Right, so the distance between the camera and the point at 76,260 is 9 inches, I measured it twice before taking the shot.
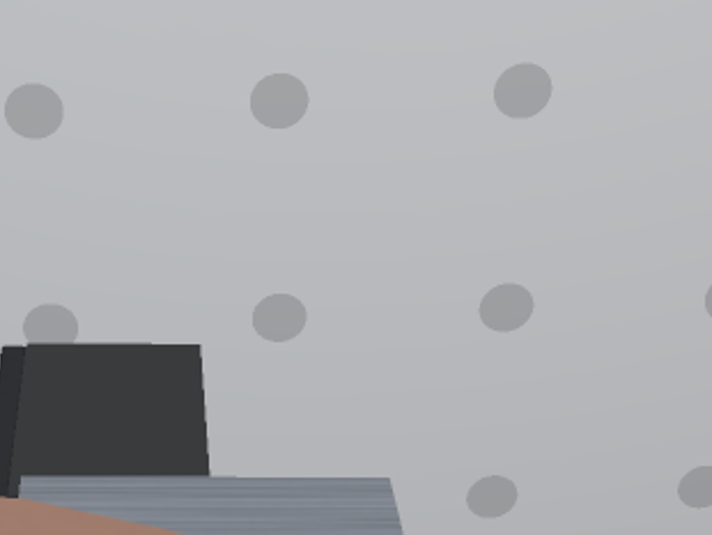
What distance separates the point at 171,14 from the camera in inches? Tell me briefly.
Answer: Relative to the camera, the point at 171,14 sits at a depth of 8 inches.
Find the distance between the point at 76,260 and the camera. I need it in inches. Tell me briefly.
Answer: The distance from the camera to the point at 76,260 is 9 inches.
